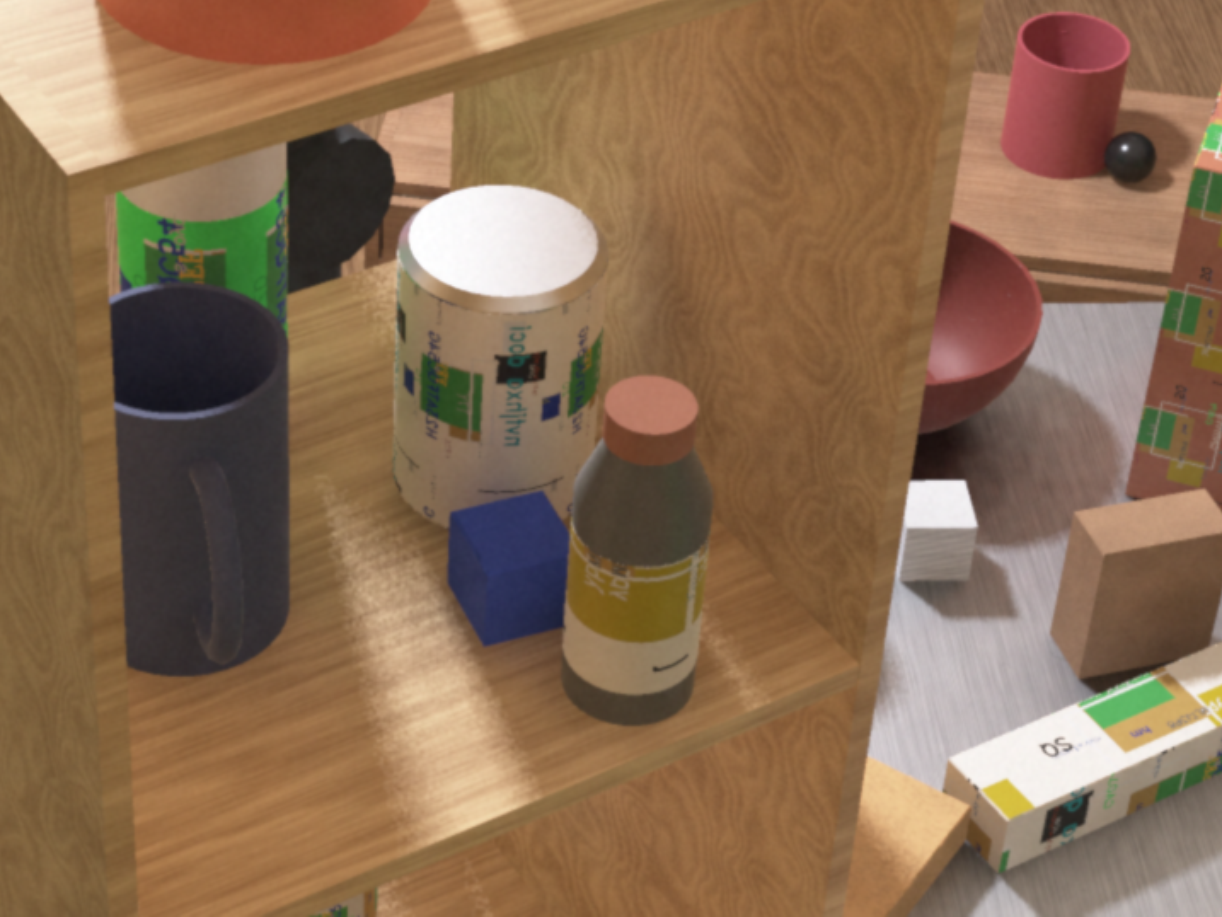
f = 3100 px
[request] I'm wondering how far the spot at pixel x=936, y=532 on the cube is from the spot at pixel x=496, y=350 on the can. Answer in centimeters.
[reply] 54.9
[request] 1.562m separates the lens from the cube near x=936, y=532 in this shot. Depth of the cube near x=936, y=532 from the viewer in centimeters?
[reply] 156.2
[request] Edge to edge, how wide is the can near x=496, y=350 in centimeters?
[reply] 7.2
